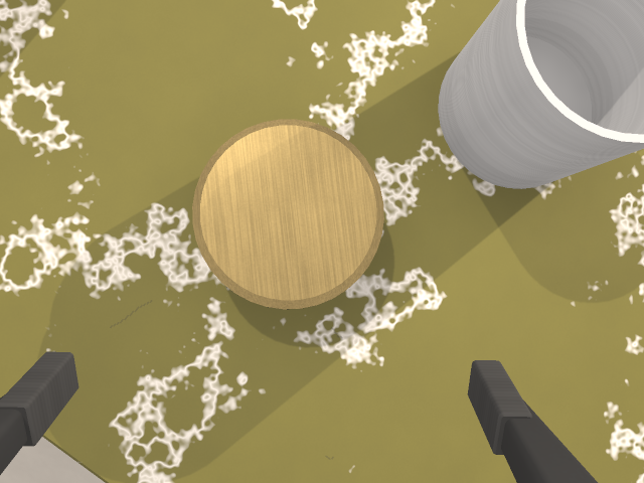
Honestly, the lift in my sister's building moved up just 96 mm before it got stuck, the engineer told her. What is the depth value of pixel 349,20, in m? 0.264m
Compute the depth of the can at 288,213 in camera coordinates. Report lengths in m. 0.219m
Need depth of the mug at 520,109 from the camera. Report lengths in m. 0.189m
